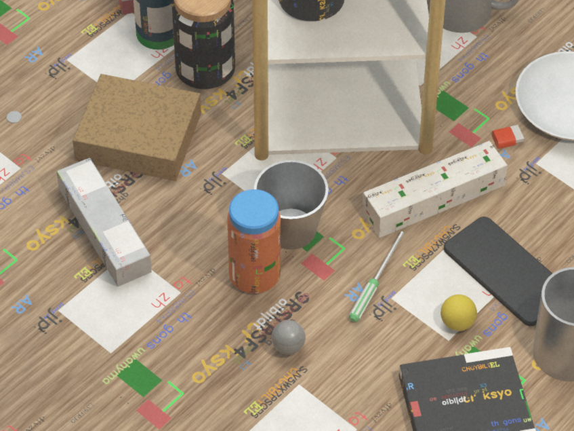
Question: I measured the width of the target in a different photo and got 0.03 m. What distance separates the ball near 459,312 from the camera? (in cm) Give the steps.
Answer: True span ≈ 4.2 cm
Edge pixels: (440, 312), (476, 312)
Apparent span = 476 − 440 = 36 px
Focal length ≈ 2090 px
Distance from the camera = focal length × true span ÷ apparent span = 2090 × 4.2 ÷ 36 = 243.8 cm
